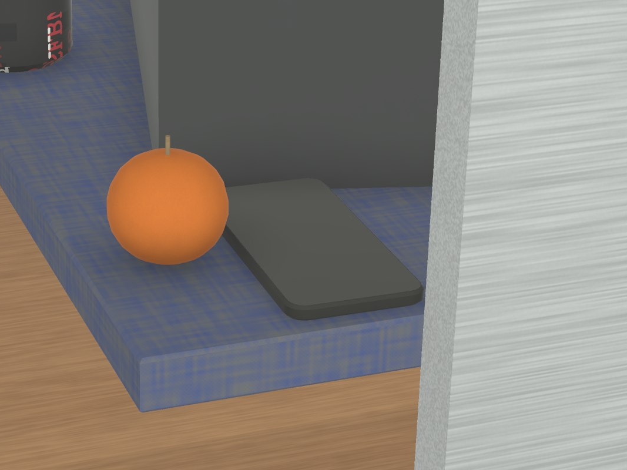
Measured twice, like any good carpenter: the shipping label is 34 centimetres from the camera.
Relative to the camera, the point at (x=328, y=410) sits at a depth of 262 centimetres.
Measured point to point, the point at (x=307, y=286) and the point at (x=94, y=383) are 174.4 centimetres apart.
